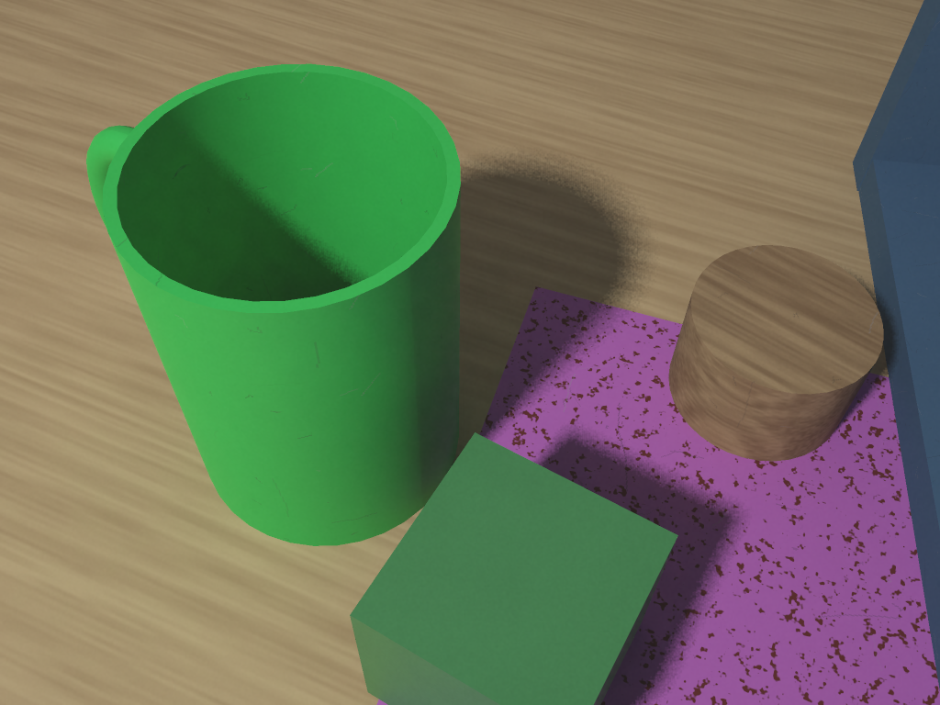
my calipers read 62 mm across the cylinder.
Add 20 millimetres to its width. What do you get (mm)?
82 millimetres
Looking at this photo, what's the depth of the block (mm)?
About 255 millimetres
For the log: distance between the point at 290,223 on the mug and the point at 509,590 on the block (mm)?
About 149 millimetres
